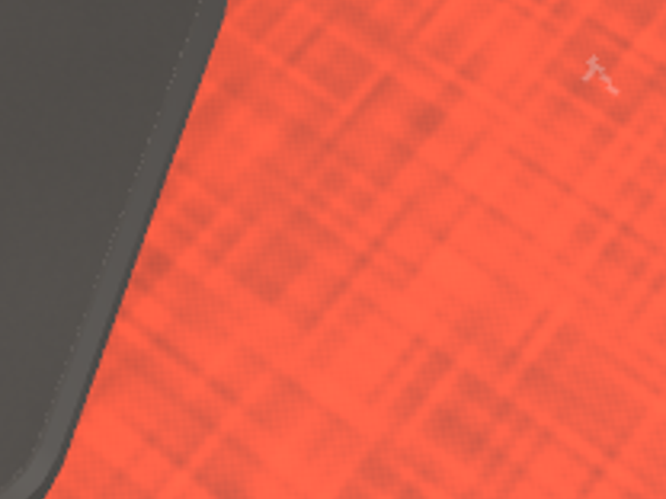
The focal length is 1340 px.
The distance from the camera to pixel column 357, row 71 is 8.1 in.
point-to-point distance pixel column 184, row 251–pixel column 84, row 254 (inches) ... 0.7
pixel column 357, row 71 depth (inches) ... 8.1
